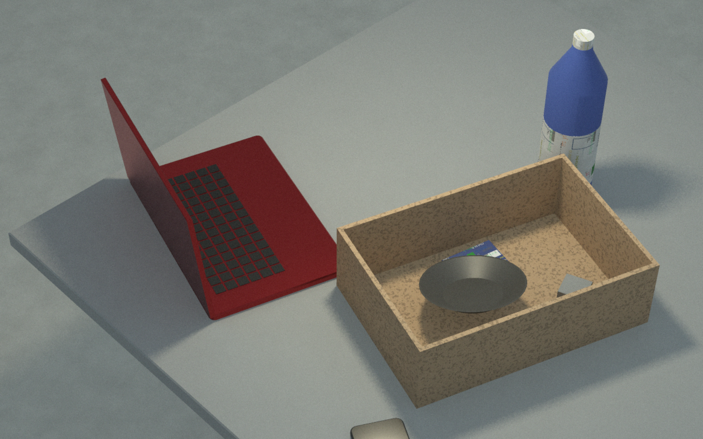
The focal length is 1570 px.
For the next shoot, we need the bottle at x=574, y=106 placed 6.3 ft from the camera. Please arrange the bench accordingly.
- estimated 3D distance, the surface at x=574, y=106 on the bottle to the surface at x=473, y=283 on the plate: 1 ft.
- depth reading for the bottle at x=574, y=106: 7.6 ft.
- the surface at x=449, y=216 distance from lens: 7.7 ft.
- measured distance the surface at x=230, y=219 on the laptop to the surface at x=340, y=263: 0.7 ft.
